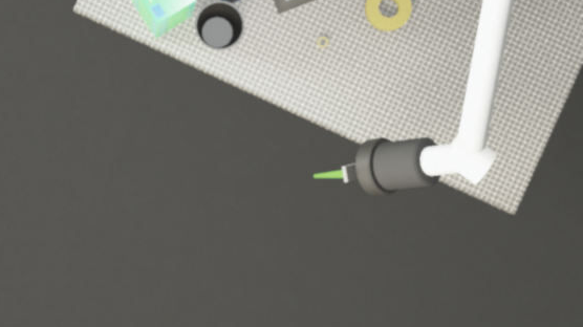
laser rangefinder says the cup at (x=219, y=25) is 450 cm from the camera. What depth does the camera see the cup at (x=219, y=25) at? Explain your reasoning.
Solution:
Depth = 450.0 cm, as given
There's nothing to calculate: the depth is 450.0 cm.
